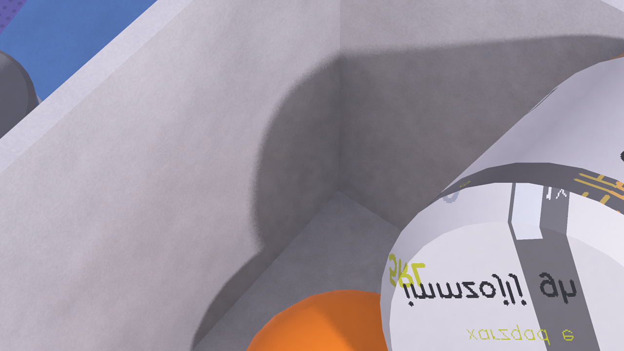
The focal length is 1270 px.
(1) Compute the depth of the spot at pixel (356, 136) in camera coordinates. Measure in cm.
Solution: It's roughly 47 centimeters from the lens.
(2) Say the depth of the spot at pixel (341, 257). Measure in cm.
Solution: Somewhere near 49 centimeters.
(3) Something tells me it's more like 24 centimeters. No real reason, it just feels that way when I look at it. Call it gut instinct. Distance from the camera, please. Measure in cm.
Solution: It's about 49 centimeters away.
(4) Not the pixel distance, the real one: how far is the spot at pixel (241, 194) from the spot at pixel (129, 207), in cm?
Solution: approx 7 centimeters
